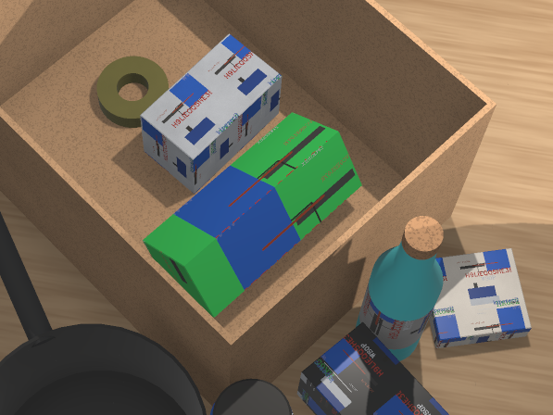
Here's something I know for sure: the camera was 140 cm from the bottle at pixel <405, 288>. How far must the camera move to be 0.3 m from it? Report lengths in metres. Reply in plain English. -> That would be 1.1 m.
